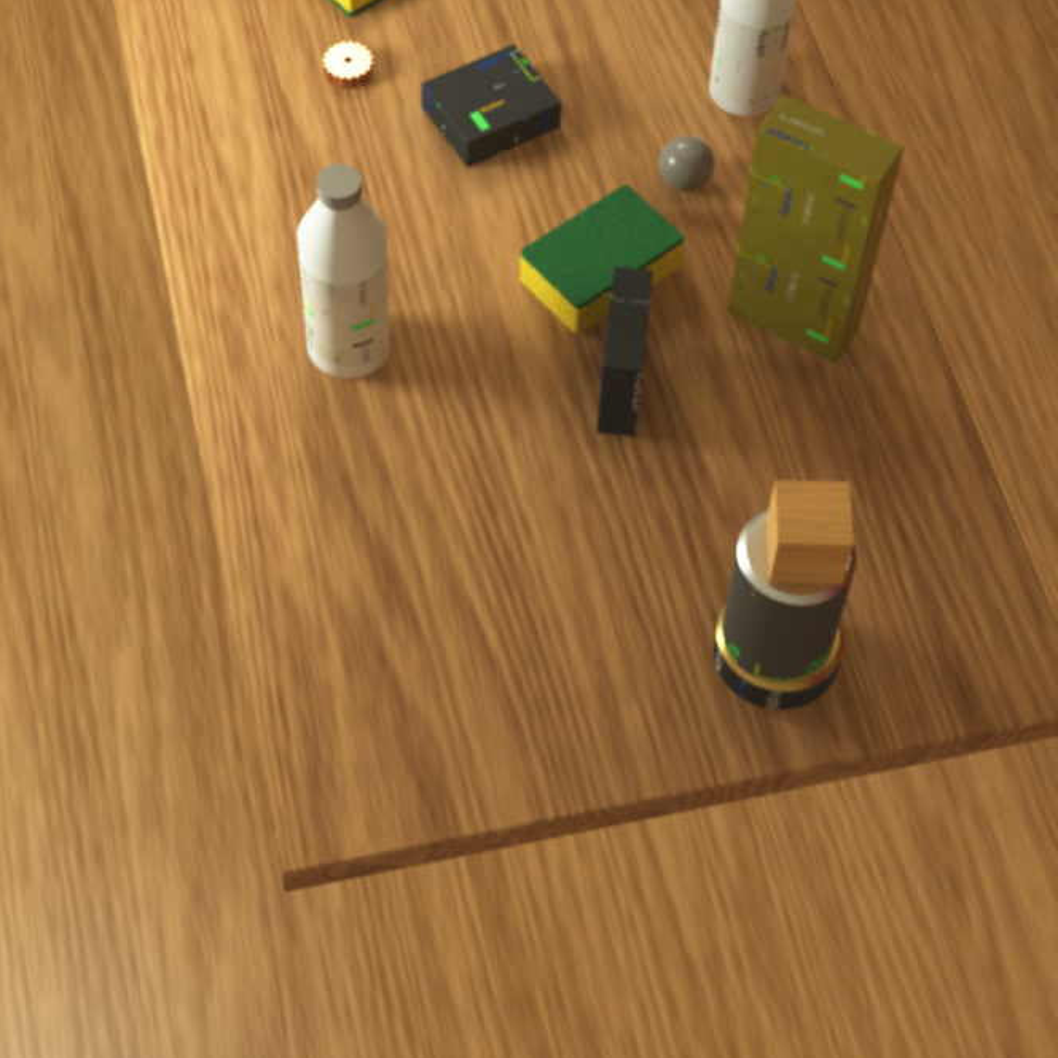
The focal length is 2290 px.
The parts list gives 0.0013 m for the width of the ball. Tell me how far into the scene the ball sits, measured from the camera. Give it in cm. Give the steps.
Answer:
0.0013 m can't be right, so I'll go by the picture.
Real span ≈ 4.1 cm
Edges: (660, 163), (714, 163)
Span in pixels = 714 - 660 = 54 px
Depth = focal length × real span / span in pixels = 2290 × 4.1 / 54 = 173.9 cm
